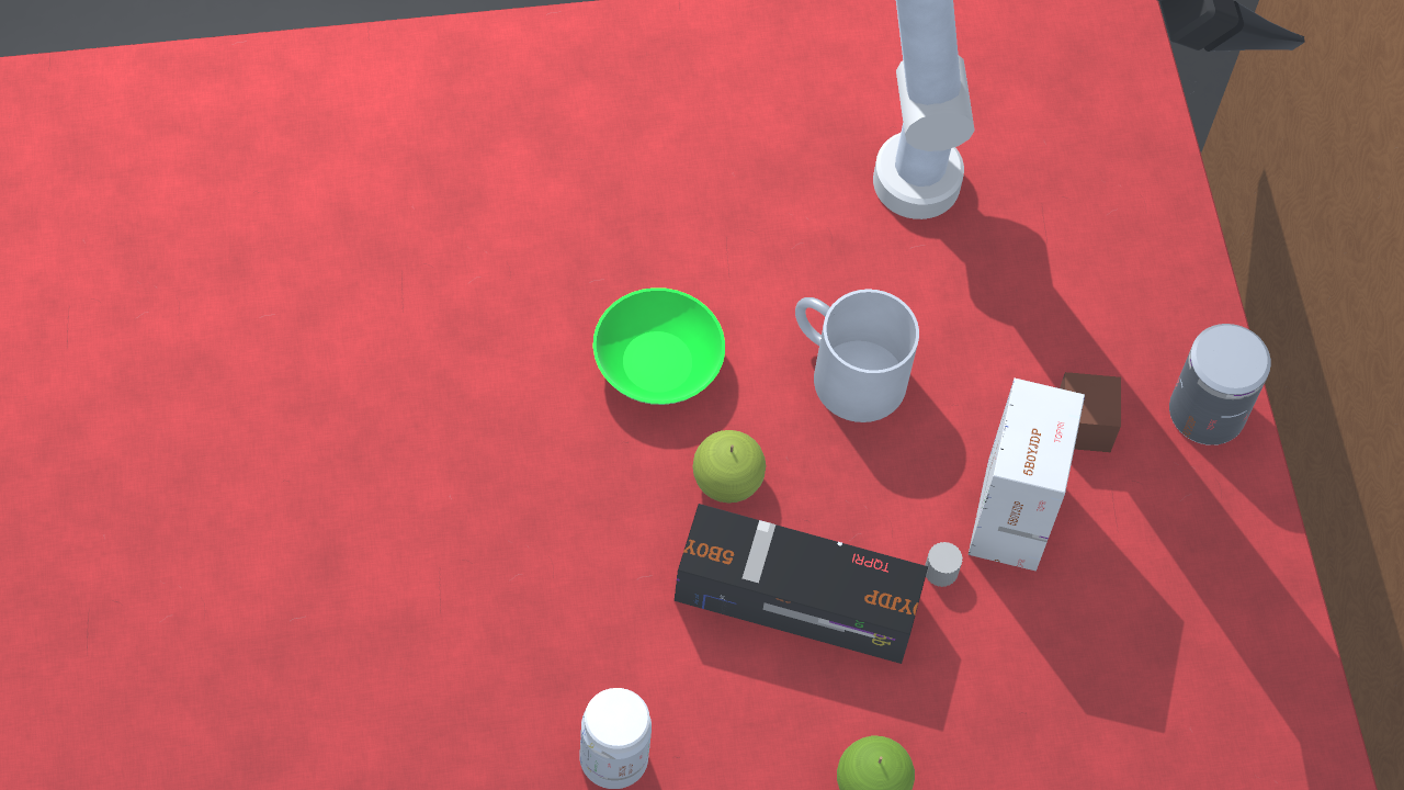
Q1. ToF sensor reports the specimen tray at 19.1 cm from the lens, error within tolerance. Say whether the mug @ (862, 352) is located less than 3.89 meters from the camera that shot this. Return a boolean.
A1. true

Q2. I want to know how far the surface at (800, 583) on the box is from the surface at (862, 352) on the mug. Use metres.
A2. The straight-line distance between the surface at (800, 583) on the box and the surface at (862, 352) on the mug is 0.29 meters.

